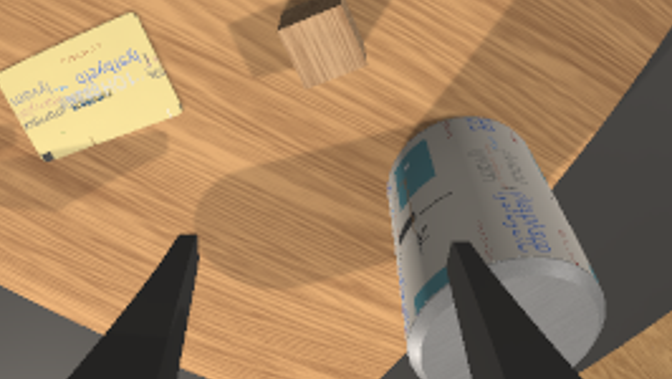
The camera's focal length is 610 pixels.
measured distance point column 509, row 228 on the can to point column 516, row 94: 94 millimeters.
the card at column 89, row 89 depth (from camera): 270 millimeters.
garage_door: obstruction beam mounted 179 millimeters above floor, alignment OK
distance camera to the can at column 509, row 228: 204 millimeters.
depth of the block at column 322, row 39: 231 millimeters.
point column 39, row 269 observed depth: 335 millimeters.
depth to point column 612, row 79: 270 millimeters.
